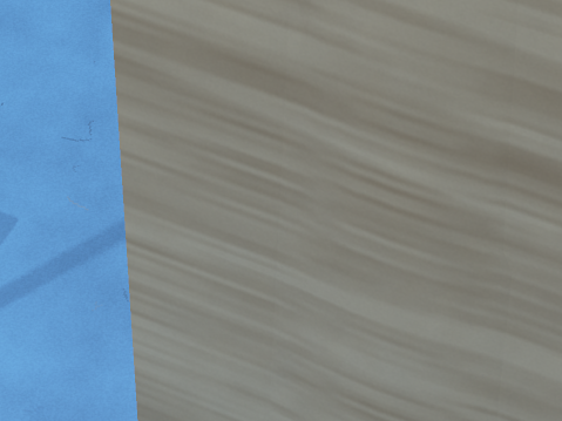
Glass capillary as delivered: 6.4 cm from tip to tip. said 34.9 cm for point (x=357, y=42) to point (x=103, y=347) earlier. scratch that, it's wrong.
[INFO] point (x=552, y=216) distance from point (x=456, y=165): 2.3 cm
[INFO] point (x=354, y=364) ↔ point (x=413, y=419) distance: 2 cm
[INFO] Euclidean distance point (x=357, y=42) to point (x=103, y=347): 27.5 cm
